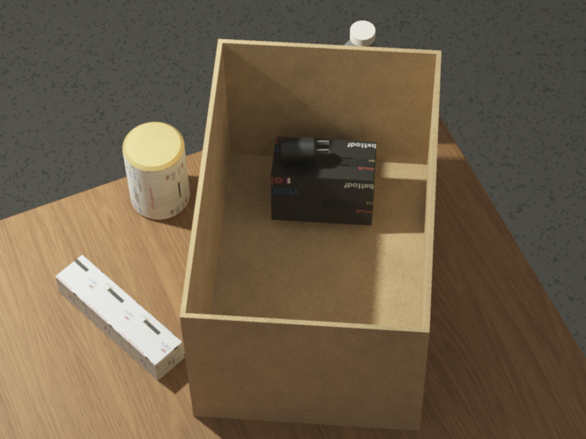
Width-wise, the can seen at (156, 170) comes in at 0.07 m.
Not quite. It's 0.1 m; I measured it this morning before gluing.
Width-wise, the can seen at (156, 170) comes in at 0.1 m.
